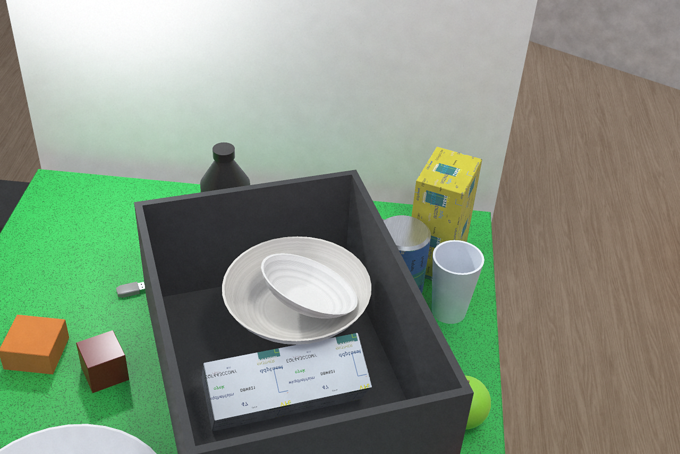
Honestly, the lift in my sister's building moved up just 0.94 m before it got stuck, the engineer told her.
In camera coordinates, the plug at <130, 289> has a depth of 1.249 m.
